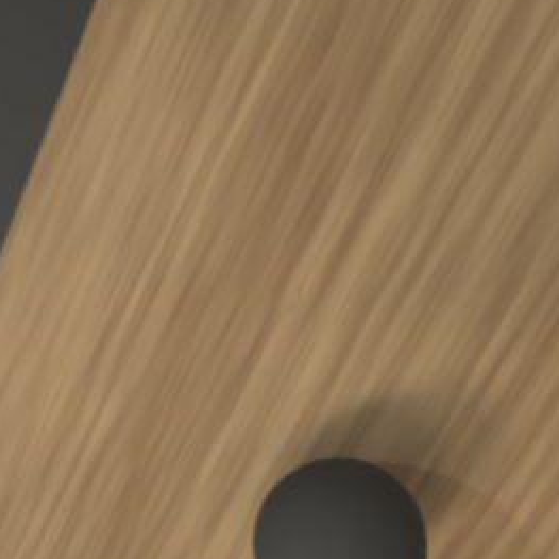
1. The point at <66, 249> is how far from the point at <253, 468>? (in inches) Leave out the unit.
2.7
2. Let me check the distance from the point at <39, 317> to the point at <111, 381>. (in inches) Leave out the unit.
0.9
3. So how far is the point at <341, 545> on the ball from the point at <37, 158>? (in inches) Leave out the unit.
4
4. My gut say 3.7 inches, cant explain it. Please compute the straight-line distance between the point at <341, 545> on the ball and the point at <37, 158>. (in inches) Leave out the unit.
4
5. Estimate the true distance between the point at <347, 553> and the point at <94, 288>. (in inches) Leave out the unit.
3.1
